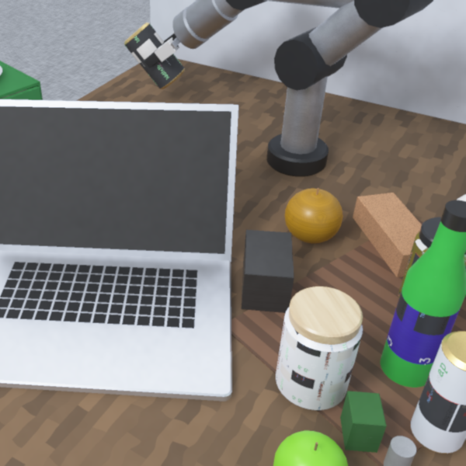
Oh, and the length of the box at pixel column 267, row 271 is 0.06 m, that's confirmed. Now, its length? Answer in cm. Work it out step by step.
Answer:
Actual size = 6.0 cm (your figure)
No estimate is needed, so the answer is 6.0 cm.
